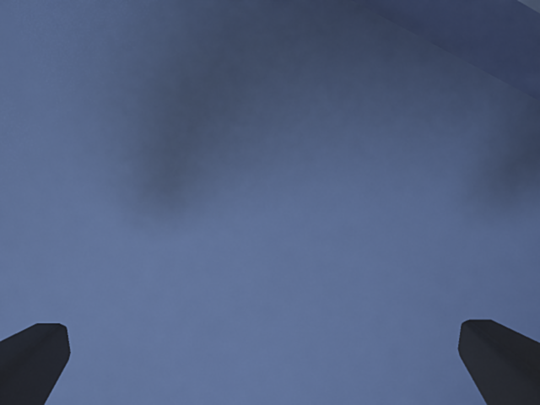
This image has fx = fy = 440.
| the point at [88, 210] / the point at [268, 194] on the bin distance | 5 cm |
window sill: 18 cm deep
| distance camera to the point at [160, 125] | 12 cm |
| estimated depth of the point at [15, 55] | 12 cm |
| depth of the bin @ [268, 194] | 13 cm |
